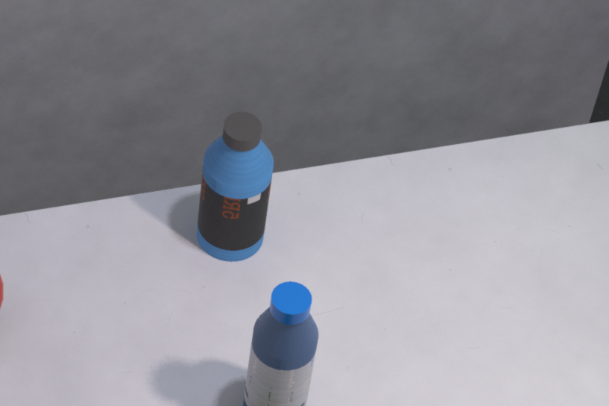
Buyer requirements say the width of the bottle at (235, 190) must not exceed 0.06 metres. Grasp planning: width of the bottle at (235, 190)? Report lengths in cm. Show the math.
Depth ≈ 171.0 cm
Edge pixels: (201, 183), (269, 190)
Apparent span = √((269 − 201)² + (190 − 183)²) = 68 px
Focal length ≈ 2140 px
Physical span = depth × apparent span ÷ focal length = 171.0 × 68 ÷ 2140 = 5.4 cm
